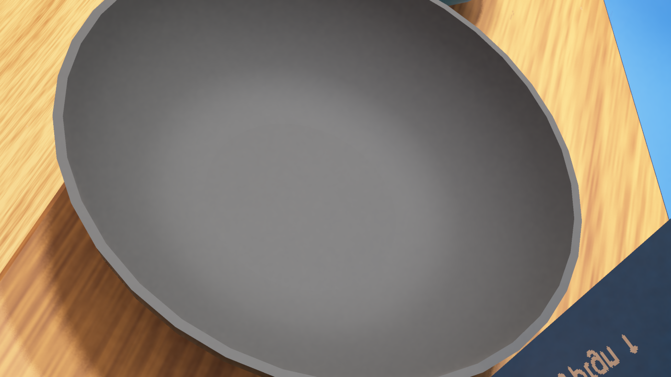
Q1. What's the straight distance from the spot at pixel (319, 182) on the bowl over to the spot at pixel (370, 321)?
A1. That's roughly 60mm.

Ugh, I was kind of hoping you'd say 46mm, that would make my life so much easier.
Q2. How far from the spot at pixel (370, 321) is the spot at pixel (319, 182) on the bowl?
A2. roughly 60mm

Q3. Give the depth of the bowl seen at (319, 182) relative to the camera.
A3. I'd say 335mm.

